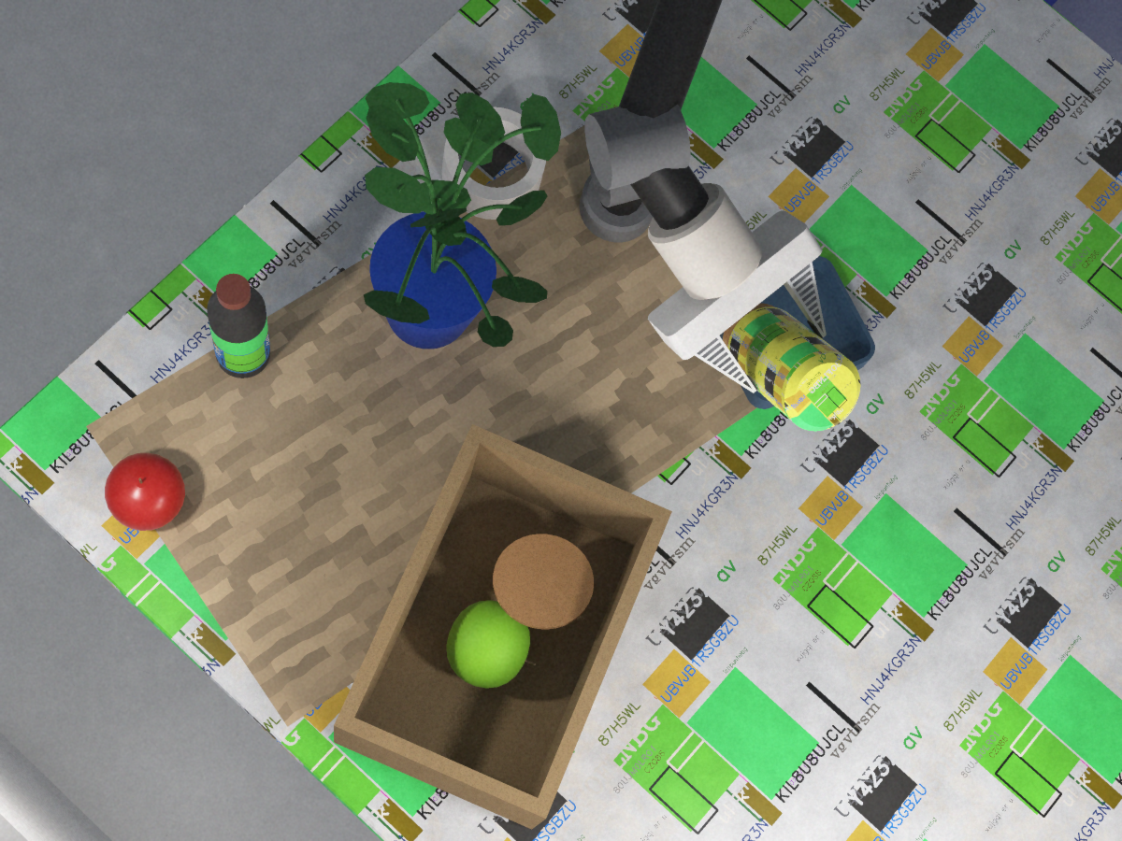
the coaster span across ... 0.09 metres
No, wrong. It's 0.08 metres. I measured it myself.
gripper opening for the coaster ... 0.08 metres
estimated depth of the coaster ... 1.41 metres
